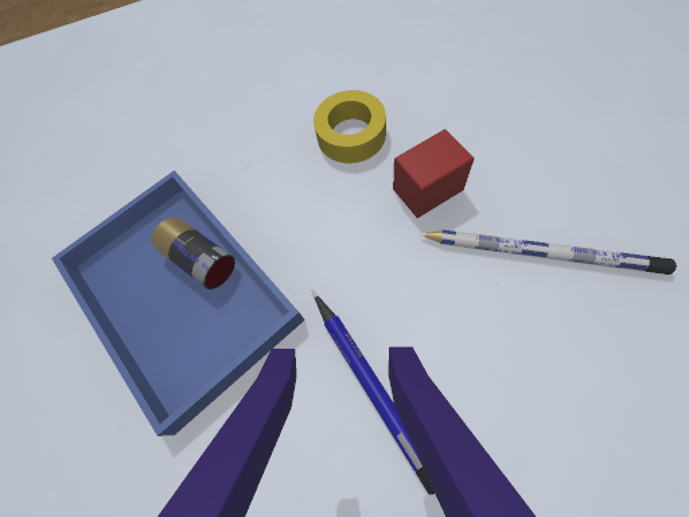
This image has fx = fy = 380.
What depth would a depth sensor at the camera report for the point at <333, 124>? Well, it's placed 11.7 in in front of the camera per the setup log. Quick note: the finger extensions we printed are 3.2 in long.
The camera is 11.7 in from the point at <333, 124>.

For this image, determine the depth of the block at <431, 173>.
The camera is 9.2 in from the block at <431, 173>.

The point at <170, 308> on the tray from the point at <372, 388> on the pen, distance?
I get 5.5 in.

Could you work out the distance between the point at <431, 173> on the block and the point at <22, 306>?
It comes to 11.5 in.

